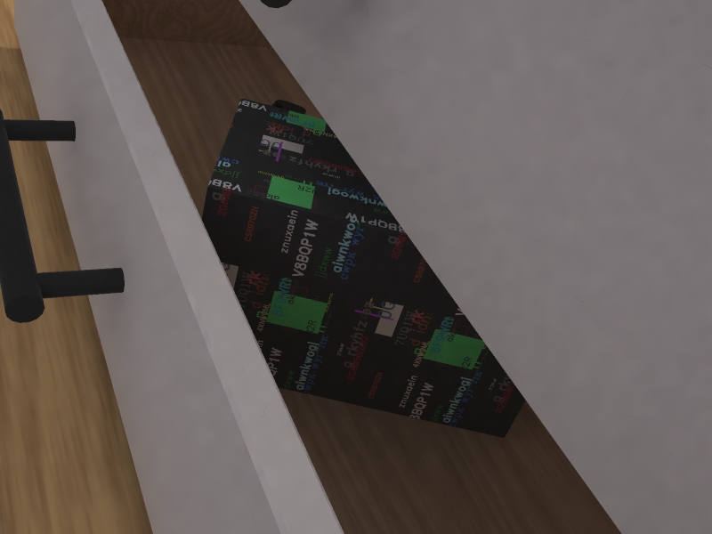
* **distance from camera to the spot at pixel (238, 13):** 51.5 centimetres.
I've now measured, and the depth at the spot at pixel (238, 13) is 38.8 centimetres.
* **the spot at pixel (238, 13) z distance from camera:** 38.8 centimetres.
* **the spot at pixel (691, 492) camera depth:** 10.6 centimetres.
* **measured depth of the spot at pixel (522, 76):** 13 centimetres.
